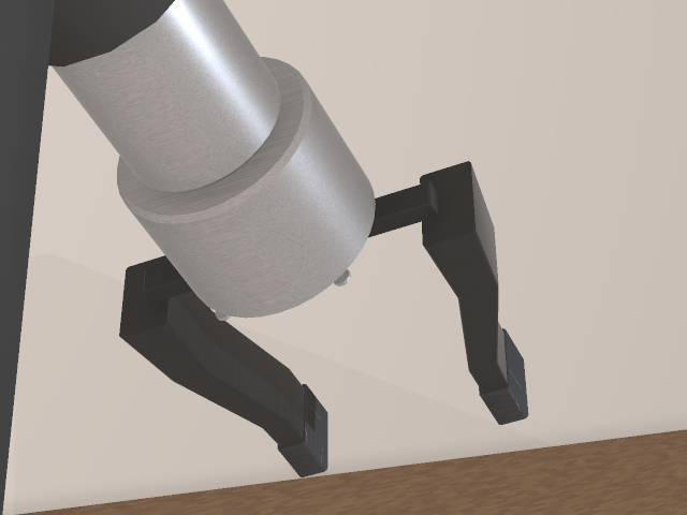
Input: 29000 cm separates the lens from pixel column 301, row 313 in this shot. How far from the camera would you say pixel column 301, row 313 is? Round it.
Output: I think there's been a mix-up: it looks like 425 cm, not 29000 cm.
